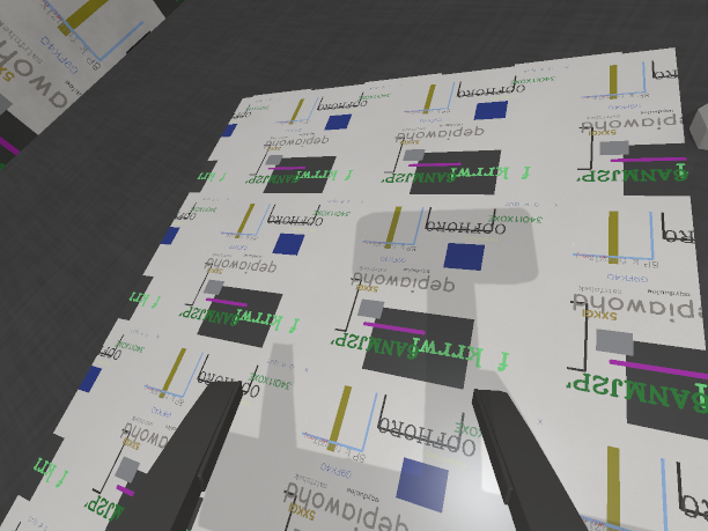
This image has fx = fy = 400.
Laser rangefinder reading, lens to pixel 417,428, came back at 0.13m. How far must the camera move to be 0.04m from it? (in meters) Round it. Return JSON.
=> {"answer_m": 0.09}
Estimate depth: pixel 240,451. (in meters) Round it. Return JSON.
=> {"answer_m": 0.15}
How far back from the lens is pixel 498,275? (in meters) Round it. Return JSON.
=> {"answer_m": 0.15}
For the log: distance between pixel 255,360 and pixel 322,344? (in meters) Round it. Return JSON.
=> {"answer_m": 0.03}
